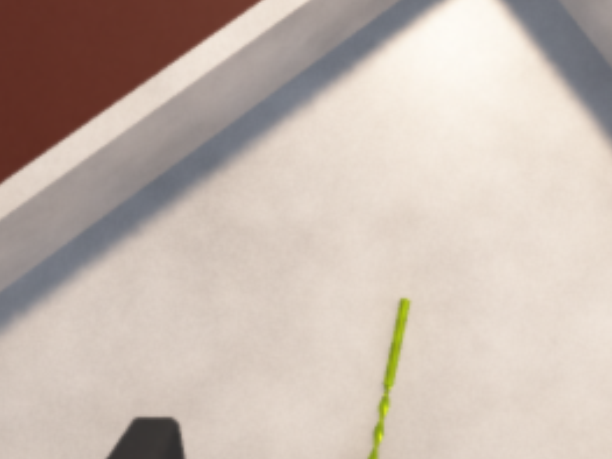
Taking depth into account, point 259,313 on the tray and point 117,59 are 8.2 centimeters apart.
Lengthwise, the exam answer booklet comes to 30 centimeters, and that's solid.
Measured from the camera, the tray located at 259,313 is 21.7 centimeters away.
